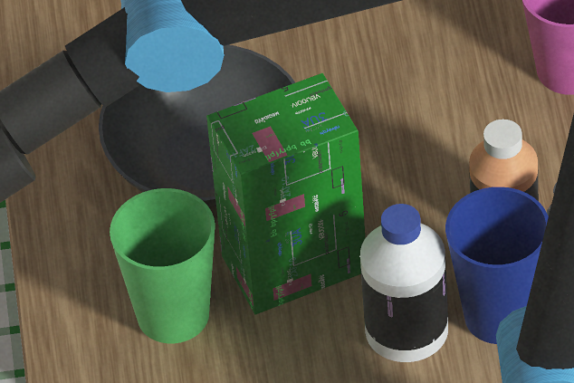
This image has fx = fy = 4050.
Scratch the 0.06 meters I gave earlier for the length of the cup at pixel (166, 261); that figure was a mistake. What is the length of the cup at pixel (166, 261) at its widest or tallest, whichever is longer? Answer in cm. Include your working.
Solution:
Depth: about 315.6 cm
Opposite edges: (155, 340), (165, 188)
Apparent span = sqrt((165 - 155)^2 + (340 - 188)^2) = 152 px
True span = depth * apparent span / focal length = 315.6 * 152 / 4050 = 11.8 cm
